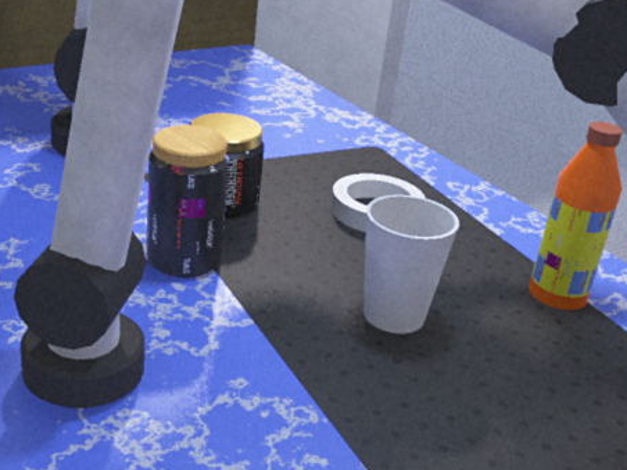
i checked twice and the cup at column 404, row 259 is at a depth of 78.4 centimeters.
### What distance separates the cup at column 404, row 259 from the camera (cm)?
78.4 cm.

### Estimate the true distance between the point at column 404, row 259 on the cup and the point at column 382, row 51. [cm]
About 152.9 cm.

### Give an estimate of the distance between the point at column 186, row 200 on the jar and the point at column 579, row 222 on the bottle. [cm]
About 37.2 cm.

